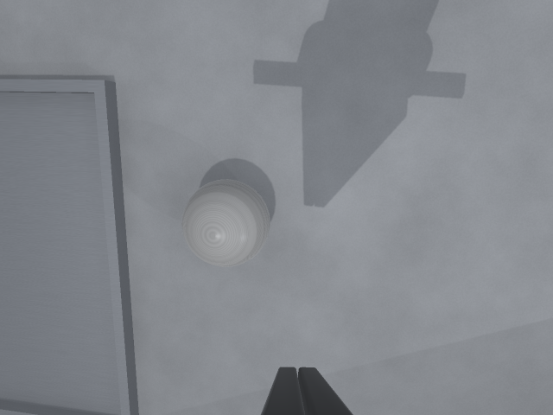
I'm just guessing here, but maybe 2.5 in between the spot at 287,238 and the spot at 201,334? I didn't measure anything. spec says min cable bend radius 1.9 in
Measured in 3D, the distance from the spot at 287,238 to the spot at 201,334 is 3.6 in.
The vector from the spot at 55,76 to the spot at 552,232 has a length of 12 in.
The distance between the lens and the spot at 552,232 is 7.9 in.
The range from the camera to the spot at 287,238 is 8.8 in.
